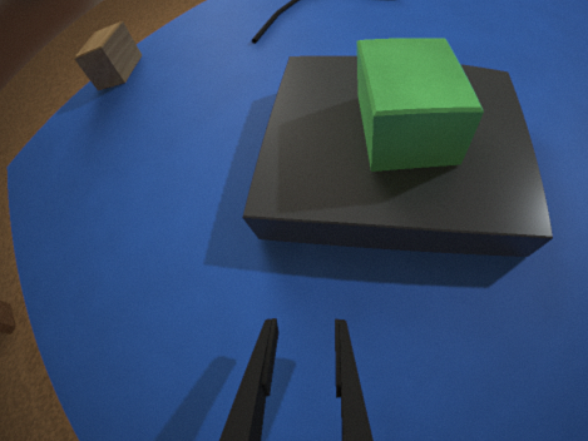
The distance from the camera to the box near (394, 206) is 13.4 cm.
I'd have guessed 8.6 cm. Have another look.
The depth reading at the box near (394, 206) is 13.4 cm.
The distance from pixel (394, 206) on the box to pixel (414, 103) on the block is 4.7 cm.
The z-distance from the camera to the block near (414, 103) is 10.7 cm.
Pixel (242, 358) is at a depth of 14.7 cm.
